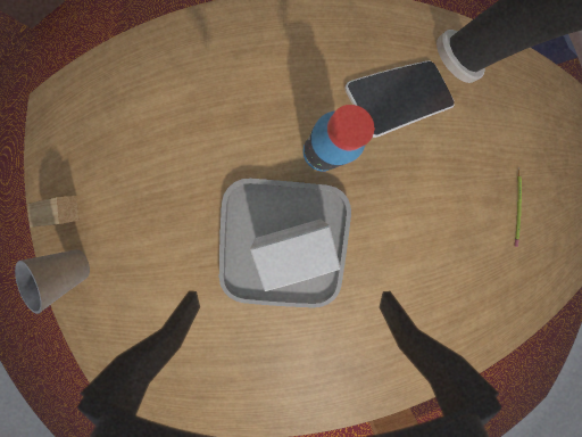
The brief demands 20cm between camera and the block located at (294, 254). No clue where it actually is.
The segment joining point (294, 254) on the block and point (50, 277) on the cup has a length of 29.4cm.
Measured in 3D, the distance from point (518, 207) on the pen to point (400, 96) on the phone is 29.2cm.
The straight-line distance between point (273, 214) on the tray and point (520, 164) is 43.4cm.
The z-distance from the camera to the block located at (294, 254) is 21.1cm.
